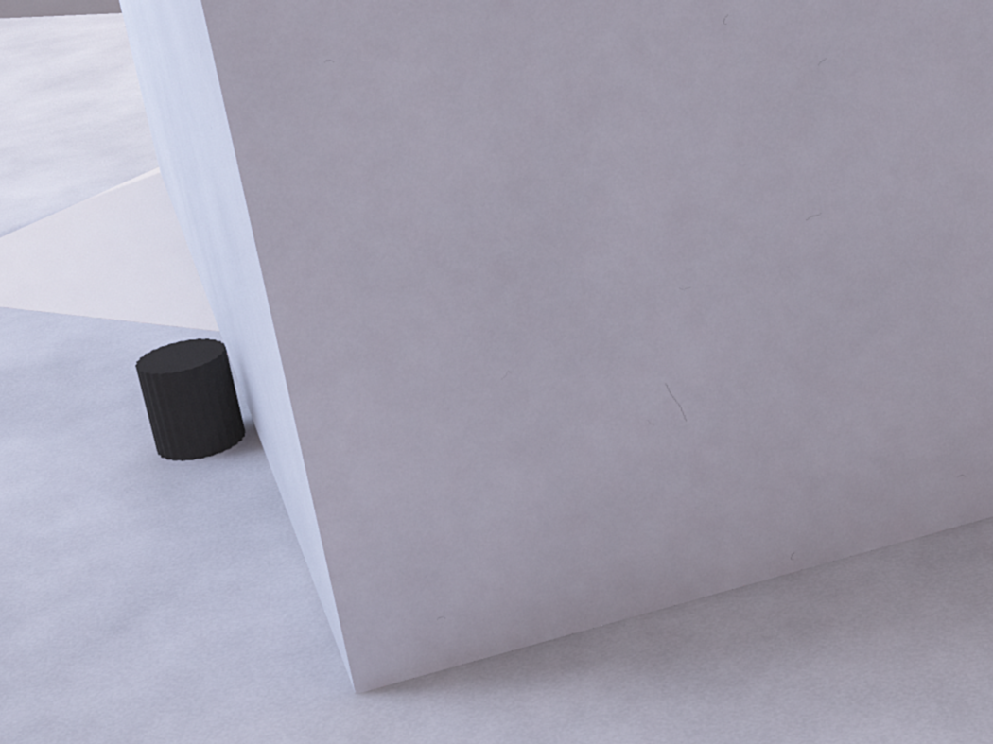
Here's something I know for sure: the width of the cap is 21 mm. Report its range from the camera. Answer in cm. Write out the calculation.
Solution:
True size = 2.1 cm (from the question)
Opposite edges: (146, 410), (234, 388)
Size in the image = √((234 − 146)² + (410 − 388)²) = 91 px
Focal length ≈ 2010 px
Distance from the camera = focal length × true size / size in the image = 2010 × 2.1 / 91 = 46.4 cm
